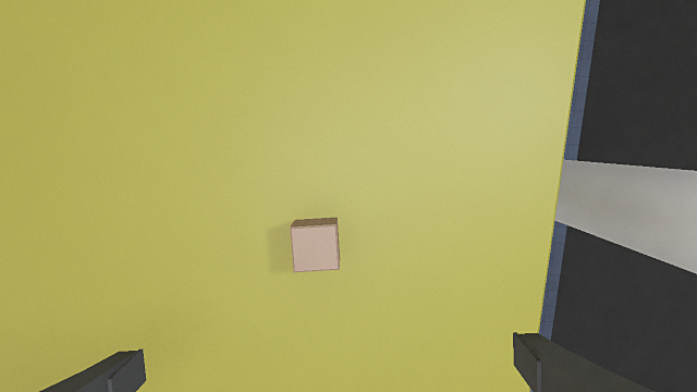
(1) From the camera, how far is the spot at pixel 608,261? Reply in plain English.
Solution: That's 32.4 inches.
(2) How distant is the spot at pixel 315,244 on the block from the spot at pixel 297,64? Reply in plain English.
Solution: That's roughly 4.5 inches.
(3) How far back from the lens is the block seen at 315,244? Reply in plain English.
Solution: Roughly 10.6 inches.
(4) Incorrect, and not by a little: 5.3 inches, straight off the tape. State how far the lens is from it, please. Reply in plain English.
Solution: 5.3 inches, going by the figure you gave.
